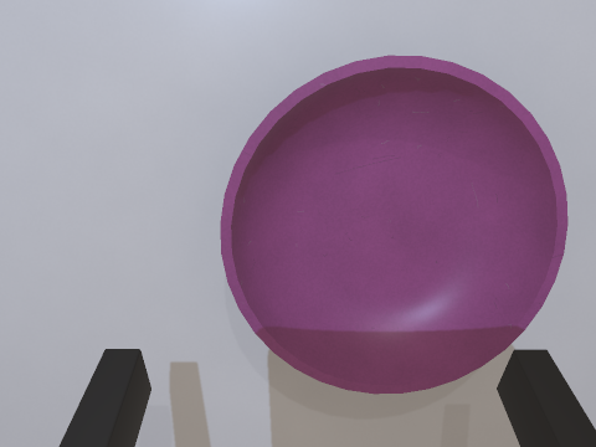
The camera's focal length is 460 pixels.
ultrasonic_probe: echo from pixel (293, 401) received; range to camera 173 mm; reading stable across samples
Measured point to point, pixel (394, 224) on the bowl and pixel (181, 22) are 93 mm apart.
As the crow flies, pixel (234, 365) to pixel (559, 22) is 160 mm.
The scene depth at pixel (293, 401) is 173 mm.
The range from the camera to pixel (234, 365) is 169 mm.
